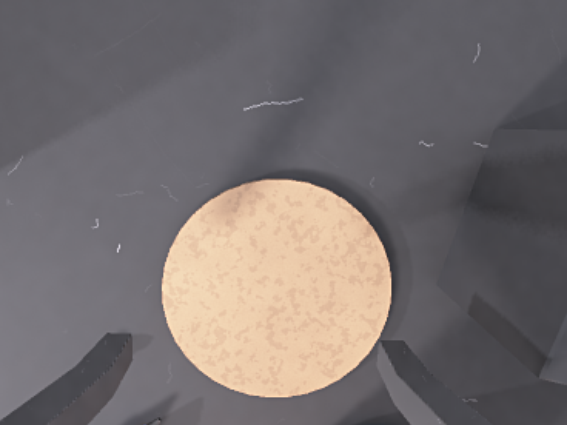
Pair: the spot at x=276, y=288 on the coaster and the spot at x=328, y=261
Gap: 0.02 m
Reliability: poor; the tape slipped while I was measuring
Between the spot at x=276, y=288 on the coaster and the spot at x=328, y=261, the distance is 0.023 m.
